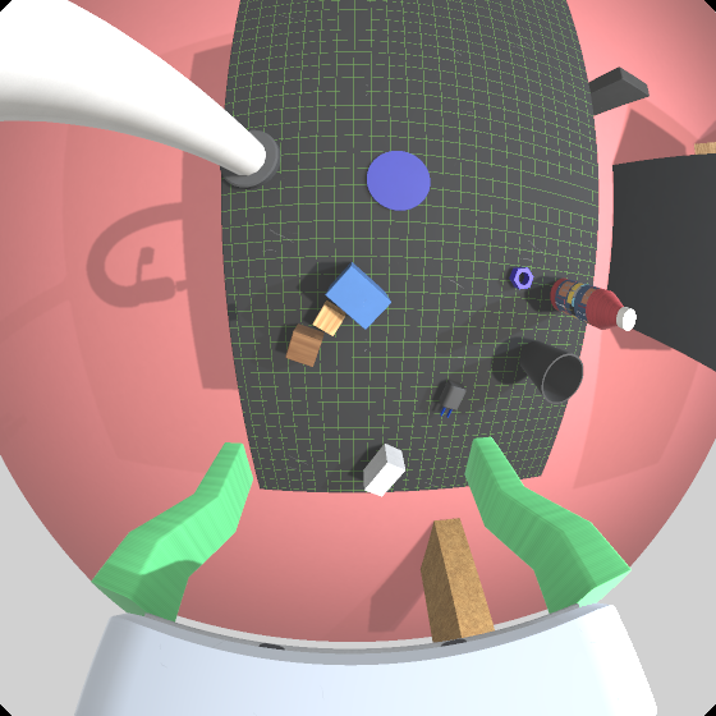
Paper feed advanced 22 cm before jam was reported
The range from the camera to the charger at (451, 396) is 48 cm.
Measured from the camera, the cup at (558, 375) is 45 cm away.
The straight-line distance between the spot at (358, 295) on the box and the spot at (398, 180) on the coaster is 18 cm.
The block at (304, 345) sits 43 cm from the camera.
